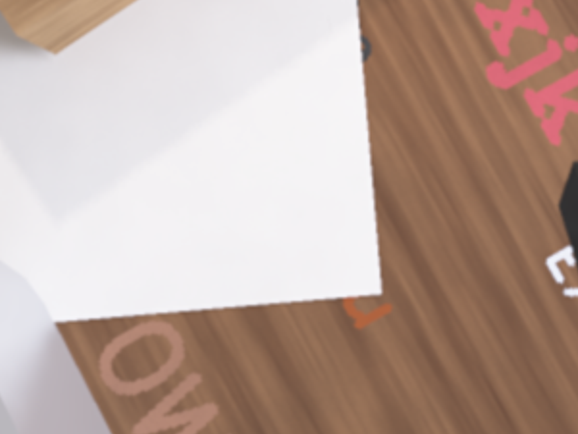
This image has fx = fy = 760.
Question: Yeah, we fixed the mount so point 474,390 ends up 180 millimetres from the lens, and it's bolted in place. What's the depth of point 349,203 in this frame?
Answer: 178 millimetres from the camera.

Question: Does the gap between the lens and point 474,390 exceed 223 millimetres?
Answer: No

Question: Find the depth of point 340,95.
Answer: 177 millimetres.

